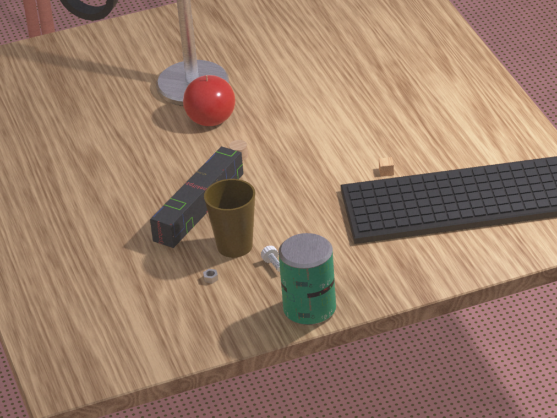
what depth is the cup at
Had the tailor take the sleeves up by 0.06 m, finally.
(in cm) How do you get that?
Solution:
Physical size ≈ 11.2 cm
Endpoints: (229, 179), (229, 256)
Size in pixels = 256 − 179 = 77 px
Focal length ≈ 1970 px
Distance = focal length × physical size / size in pixels = 1970 × 11.2 / 77 = 286.5 cm
